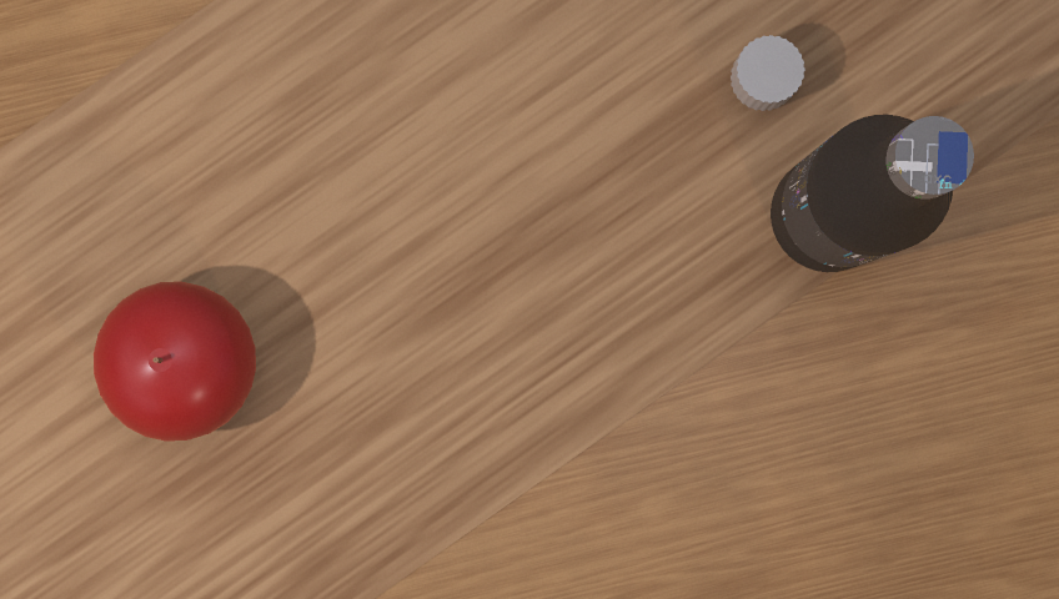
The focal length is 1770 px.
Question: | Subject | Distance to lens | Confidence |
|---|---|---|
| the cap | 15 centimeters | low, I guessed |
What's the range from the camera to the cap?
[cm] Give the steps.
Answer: Real size: about 3.7 cm
Edge pixels: (740, 99), (793, 46)
Size in pixels = sqrt((793 - 740)^2 + (99 - 46)^2) = 75 px
Distance = focal length * real size / size in pixels = 1770 * 3.7 / 75 = 87.3 cm
